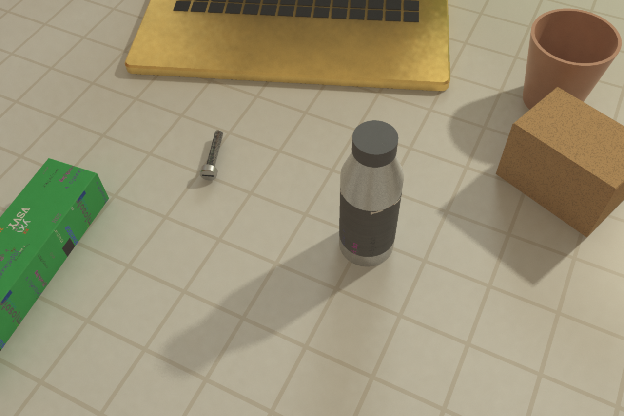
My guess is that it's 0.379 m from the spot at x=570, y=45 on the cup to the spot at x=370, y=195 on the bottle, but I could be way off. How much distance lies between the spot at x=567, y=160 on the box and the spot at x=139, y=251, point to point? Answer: The distance is about 0.345 m.
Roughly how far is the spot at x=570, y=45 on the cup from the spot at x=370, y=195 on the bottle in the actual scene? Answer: Estimated: 0.293 m.
